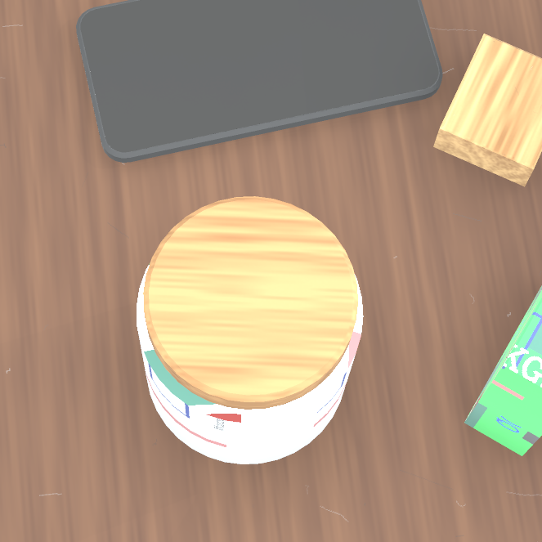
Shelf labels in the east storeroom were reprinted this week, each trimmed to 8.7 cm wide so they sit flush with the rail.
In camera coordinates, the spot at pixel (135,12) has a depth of 67.4 cm.
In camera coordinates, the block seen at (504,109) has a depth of 65 cm.
